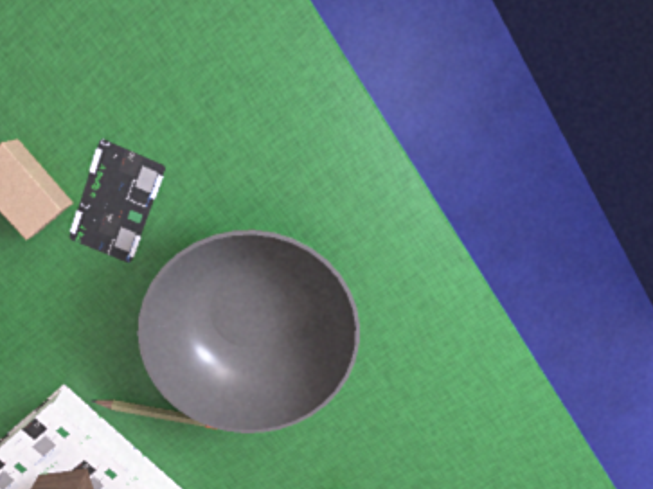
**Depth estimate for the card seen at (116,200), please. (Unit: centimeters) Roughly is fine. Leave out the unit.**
43

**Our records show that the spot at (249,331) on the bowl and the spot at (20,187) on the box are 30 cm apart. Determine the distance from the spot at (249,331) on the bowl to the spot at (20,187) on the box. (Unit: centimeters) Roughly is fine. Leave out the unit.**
30

